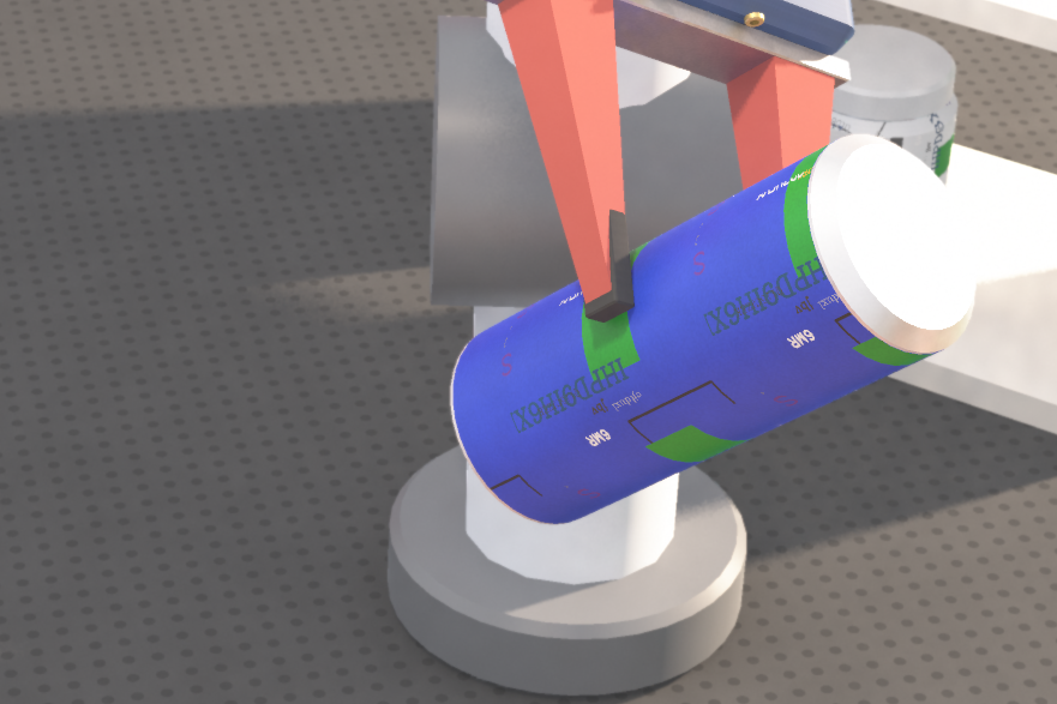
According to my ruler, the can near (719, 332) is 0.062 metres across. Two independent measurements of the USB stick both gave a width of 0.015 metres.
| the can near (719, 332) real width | 0.062 metres |
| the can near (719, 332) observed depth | 0.882 metres |
